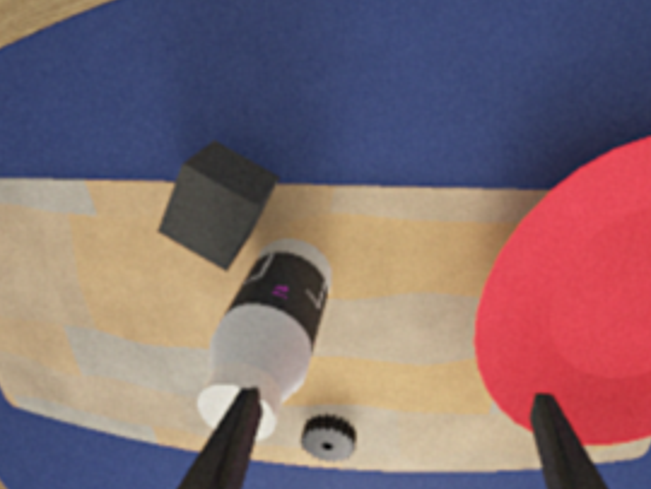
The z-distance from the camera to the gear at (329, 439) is 311 millimeters.
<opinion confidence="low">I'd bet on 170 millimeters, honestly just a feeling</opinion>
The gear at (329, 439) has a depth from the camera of 311 millimeters.
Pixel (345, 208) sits 251 millimeters from the camera.
